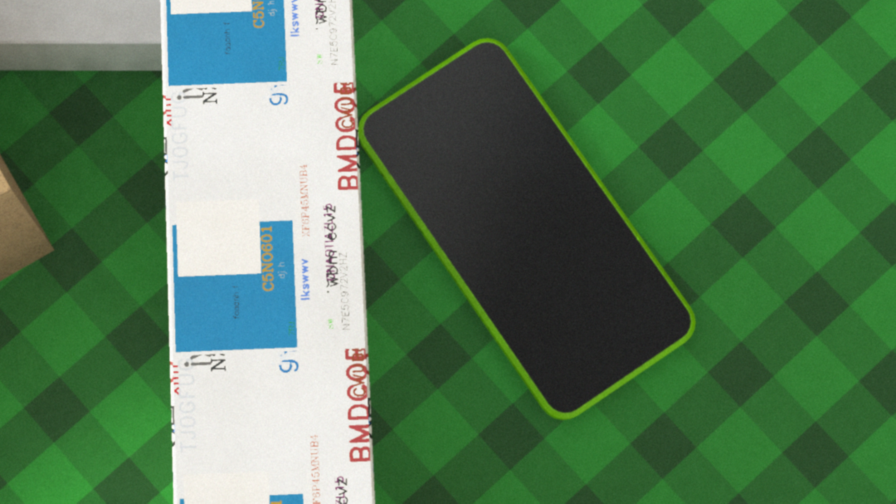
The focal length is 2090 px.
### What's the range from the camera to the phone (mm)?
800 mm

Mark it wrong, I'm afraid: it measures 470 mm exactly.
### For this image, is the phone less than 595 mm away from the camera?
Yes

